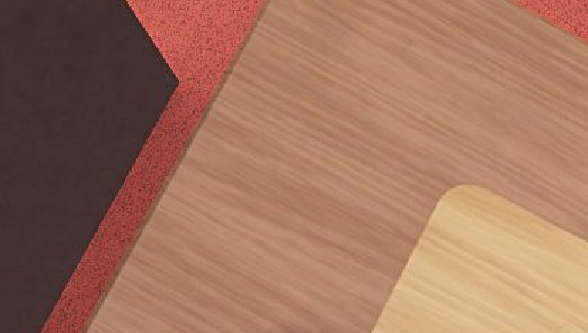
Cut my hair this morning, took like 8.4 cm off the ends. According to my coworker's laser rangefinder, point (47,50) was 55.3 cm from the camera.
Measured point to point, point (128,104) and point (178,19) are 21.4 cm apart.
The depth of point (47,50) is 55.3 cm.
